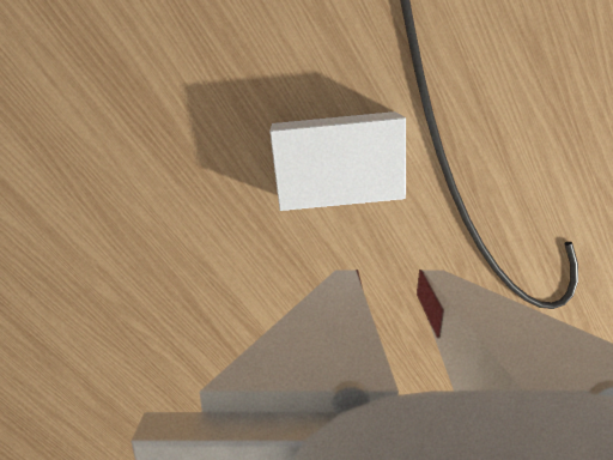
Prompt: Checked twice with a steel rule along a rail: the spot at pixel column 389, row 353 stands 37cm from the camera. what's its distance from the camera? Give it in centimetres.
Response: It's 37cm, as stated.

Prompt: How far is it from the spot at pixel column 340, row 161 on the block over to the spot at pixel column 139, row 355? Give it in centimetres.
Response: 25cm

